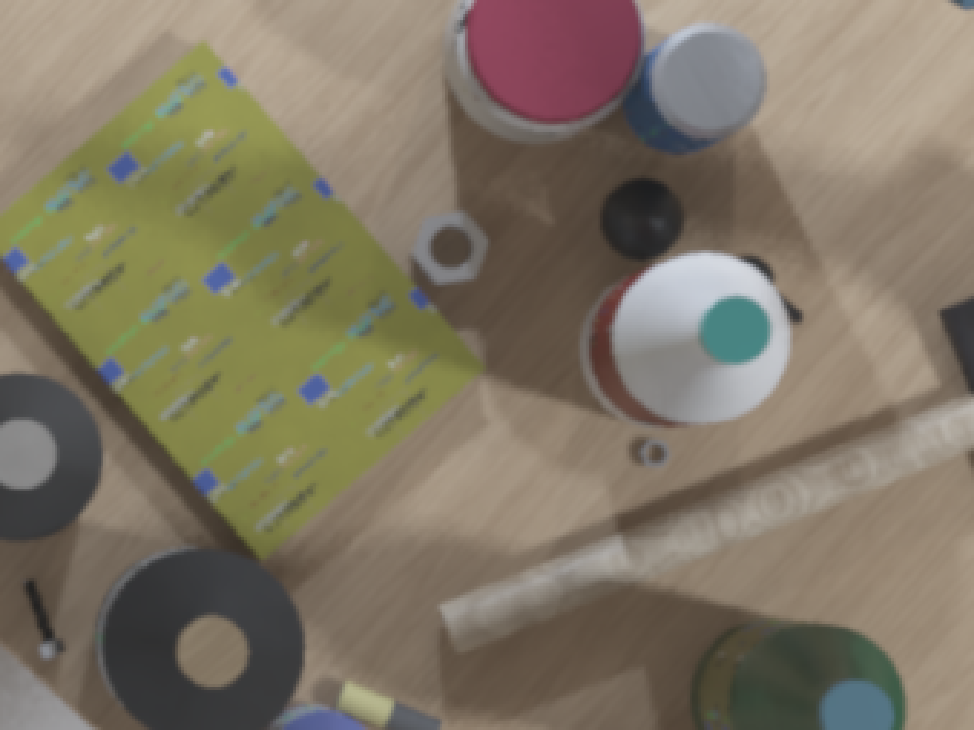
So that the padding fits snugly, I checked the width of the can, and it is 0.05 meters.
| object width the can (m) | 0.05 |
